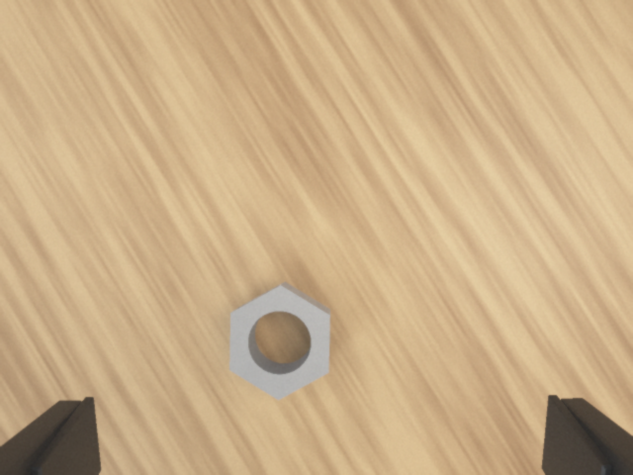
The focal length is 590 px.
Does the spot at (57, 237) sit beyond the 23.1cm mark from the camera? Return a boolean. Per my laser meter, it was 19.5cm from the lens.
False
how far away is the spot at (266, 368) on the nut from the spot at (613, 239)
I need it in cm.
11.7cm.
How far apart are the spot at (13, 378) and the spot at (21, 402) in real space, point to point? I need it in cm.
0.8cm.
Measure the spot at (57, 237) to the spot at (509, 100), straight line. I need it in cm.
15.4cm.
